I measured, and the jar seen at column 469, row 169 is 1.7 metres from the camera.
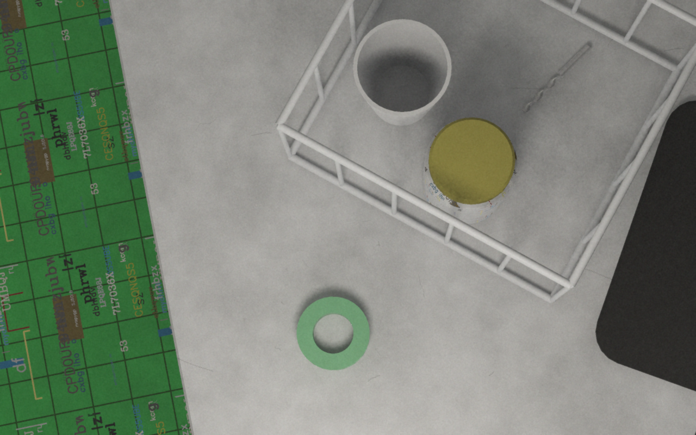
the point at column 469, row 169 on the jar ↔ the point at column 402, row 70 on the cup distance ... 0.21 metres
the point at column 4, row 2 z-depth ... 3.14 metres
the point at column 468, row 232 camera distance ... 1.66 metres
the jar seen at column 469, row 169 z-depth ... 1.7 metres
